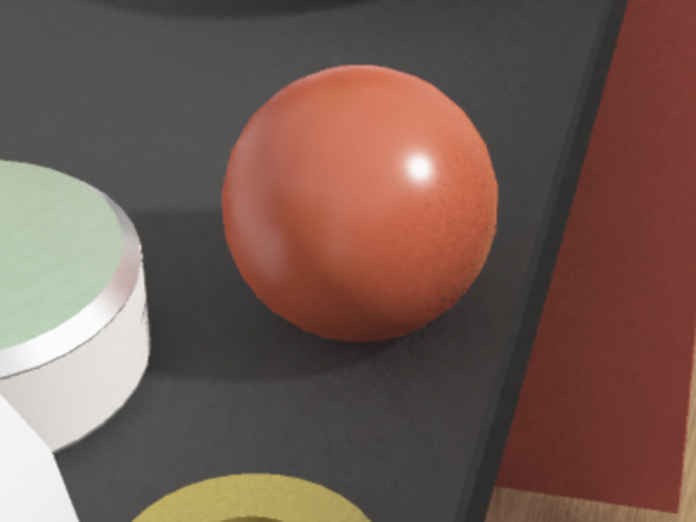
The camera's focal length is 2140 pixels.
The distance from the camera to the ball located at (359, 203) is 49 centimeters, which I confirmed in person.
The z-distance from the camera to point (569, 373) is 137 centimeters.
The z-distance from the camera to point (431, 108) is 50 centimeters.
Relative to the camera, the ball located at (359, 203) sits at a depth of 49 centimeters.
